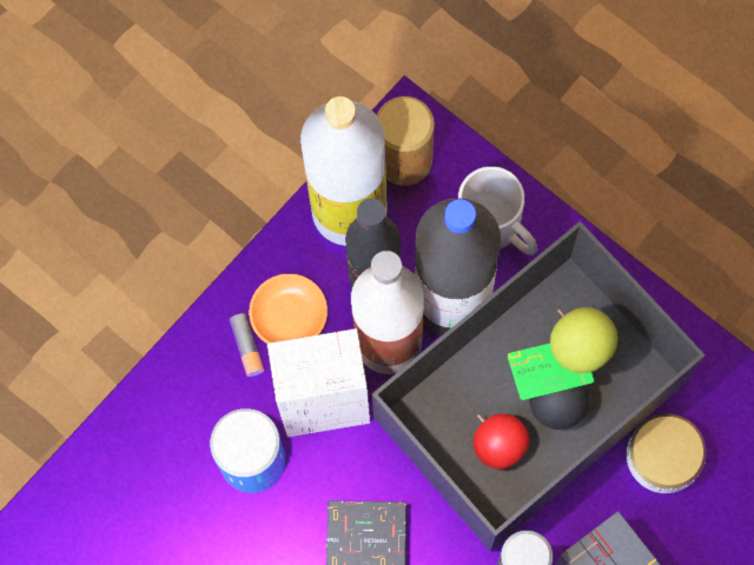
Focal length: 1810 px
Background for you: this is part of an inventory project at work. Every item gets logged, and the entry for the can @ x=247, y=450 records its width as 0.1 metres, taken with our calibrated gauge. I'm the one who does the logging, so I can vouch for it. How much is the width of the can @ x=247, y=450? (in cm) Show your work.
Actual size ≈ 10.0 cm (given)
So the width is 10.0 cm.
